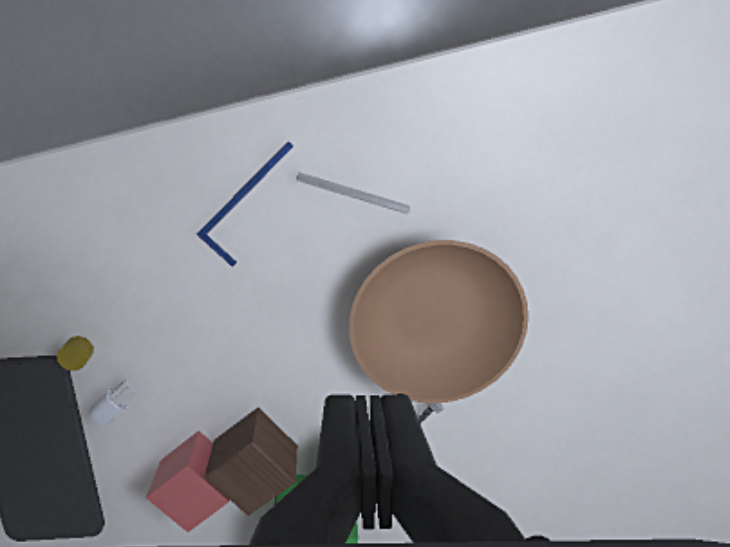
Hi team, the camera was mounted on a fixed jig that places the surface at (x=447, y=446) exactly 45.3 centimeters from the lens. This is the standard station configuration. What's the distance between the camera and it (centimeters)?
45.3
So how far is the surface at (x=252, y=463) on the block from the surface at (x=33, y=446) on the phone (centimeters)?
16.3
